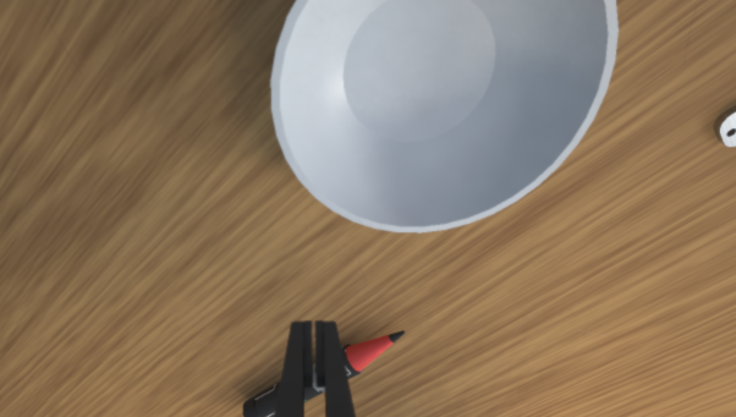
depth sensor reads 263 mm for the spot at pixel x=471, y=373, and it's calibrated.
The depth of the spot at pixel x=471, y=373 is 263 mm.
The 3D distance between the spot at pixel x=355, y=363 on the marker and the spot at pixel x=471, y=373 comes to 81 mm.
